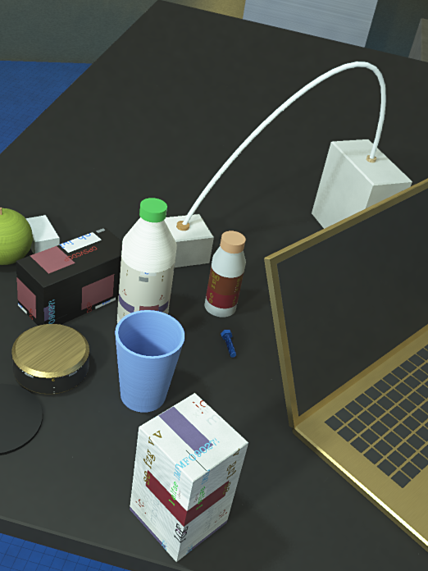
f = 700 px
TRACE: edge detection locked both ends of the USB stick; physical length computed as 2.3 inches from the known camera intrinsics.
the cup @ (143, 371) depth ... 28.9 inches
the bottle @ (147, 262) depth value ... 31.5 inches
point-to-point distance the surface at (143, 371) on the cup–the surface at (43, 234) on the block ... 12.8 inches
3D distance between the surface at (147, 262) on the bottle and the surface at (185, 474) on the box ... 11.5 inches
